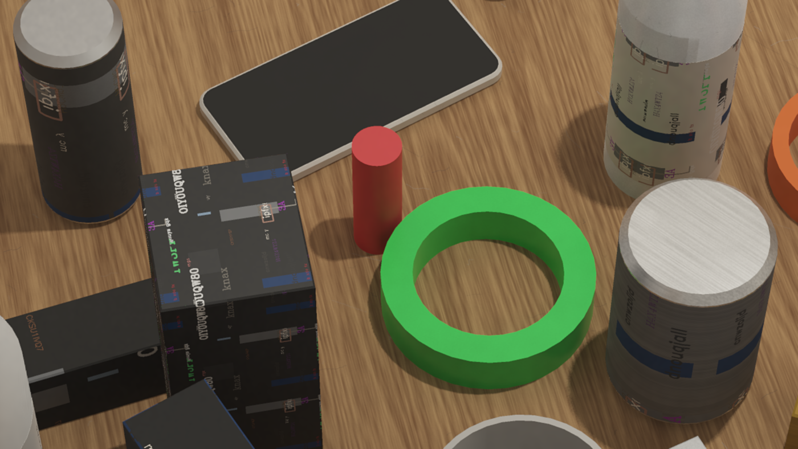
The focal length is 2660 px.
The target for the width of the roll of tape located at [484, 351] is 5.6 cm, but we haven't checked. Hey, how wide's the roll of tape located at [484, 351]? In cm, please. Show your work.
Distance ≈ 132.4 cm
Edge pixels: (381, 287), (595, 287)
Apparent span = 595 - 381 = 214 px
True span = distance × apparent span / focal length = 132.4 × 214 / 2660 = 10.7 cm
